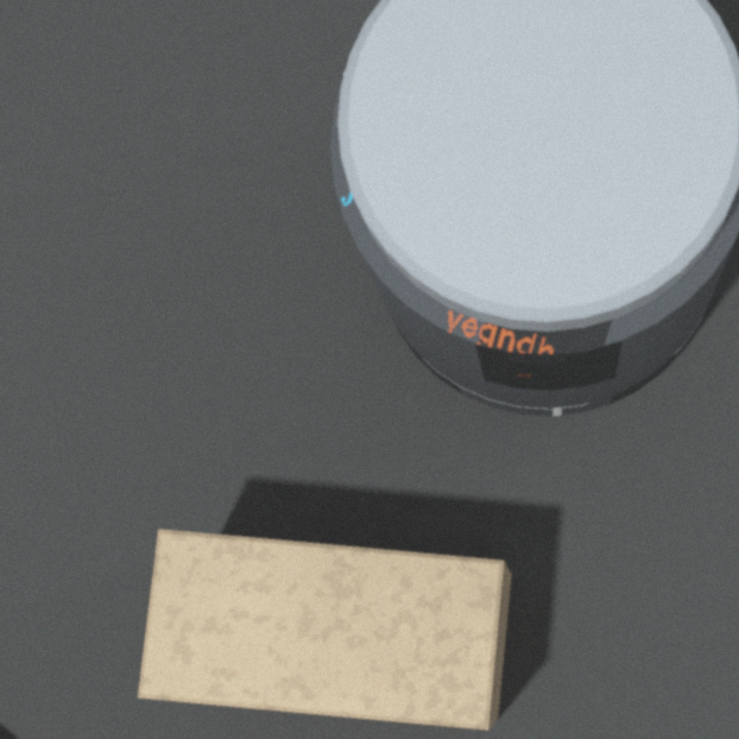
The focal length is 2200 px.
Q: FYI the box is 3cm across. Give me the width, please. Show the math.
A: Real span = 3.0 cm (from the question)
Answer: 3.0 cm
